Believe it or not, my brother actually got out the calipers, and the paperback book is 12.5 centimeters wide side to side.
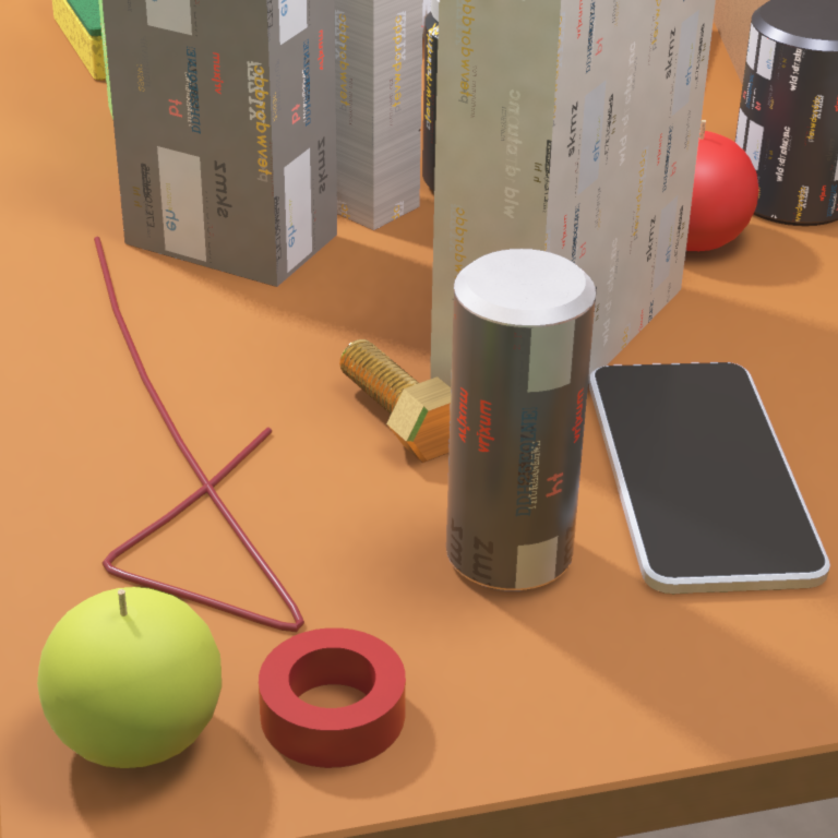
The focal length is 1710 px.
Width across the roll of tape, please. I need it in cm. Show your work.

Depth ≈ 61.9 cm
Edges: (259, 697), (405, 697)
Span in the image = 405 - 259 = 146 px
Physical span = depth * span in the image / focal length = 61.9 * 146 / 1710 = 5.3 cm
